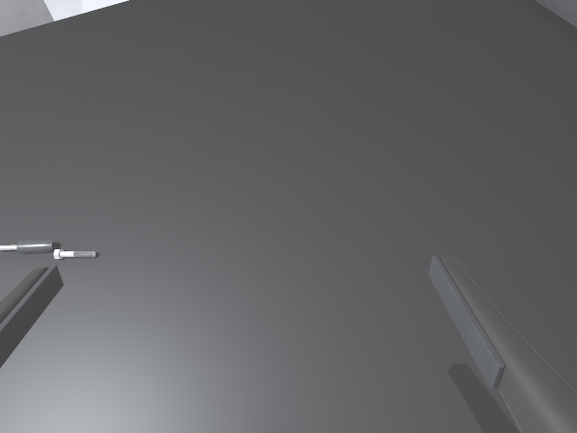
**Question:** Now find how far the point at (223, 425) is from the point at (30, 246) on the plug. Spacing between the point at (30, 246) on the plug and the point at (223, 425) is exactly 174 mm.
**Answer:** 174 mm.

